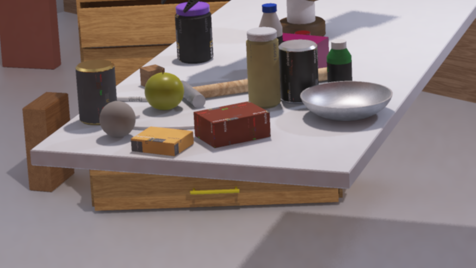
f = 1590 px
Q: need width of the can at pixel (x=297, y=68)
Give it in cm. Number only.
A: 7
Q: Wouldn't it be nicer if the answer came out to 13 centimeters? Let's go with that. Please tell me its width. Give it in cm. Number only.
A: 7
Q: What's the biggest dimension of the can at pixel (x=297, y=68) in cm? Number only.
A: 12
